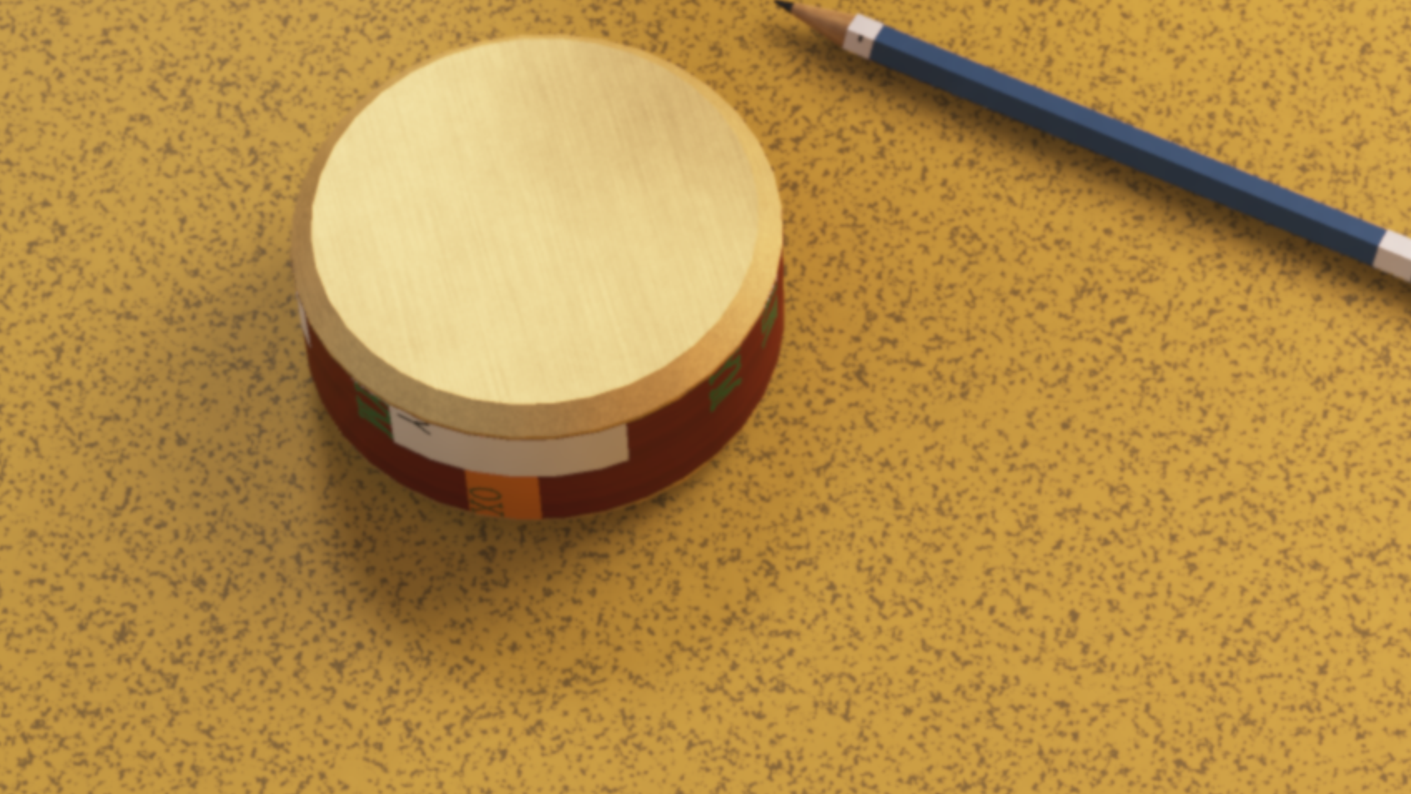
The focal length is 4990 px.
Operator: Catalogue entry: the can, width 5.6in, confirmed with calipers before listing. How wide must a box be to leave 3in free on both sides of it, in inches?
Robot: 11.6in
